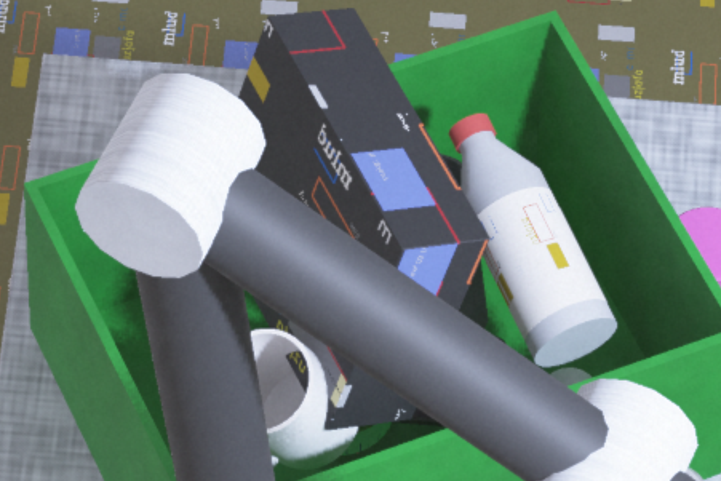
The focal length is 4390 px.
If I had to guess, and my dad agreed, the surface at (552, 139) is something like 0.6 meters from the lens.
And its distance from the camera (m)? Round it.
3.2
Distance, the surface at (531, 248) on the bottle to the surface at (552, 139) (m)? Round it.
0.2
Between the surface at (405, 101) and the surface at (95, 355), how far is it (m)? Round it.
0.3
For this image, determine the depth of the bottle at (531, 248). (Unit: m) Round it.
3
